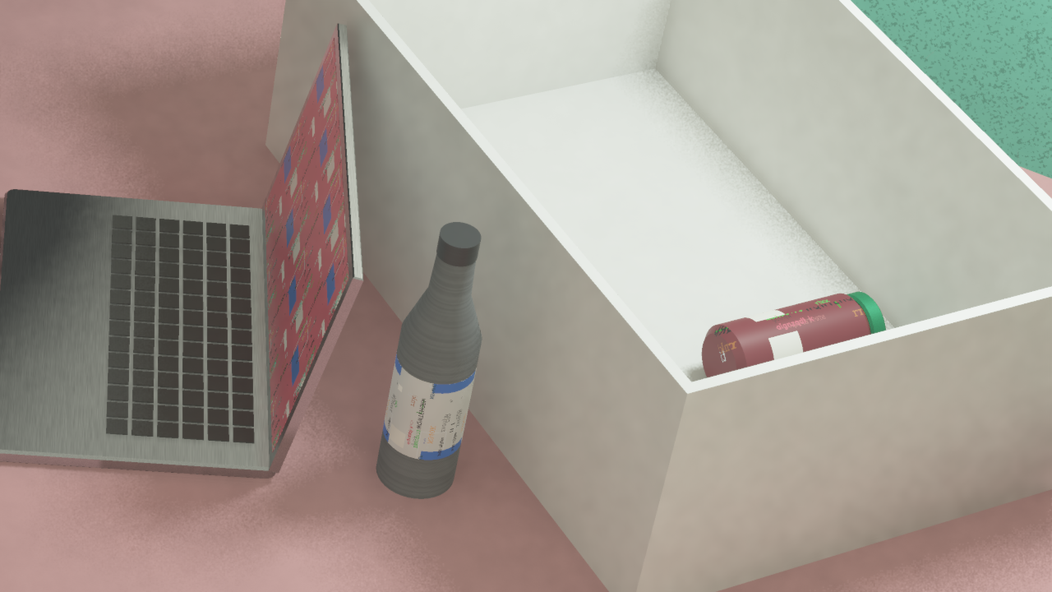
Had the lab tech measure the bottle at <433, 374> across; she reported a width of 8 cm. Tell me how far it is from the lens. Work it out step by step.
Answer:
Real size = 8.0 cm (given)
Opposite edges: (397, 352), (476, 368)
Size in pixels = sqrt((476 - 397)**2 + (368 - 352)**2) = 81 px
Focal length ~ 3200 px
Depth = focal length * real size / size in pixels = 3200 * 8.0 / 81 = 316.0 cm
